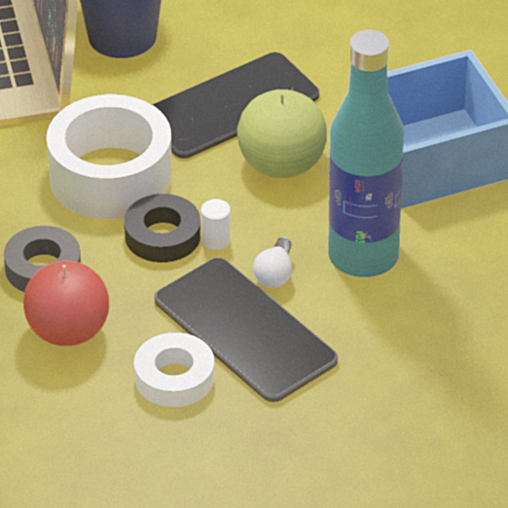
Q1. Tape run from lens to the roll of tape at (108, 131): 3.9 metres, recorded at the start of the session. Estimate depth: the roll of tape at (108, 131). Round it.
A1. 3.9 metres

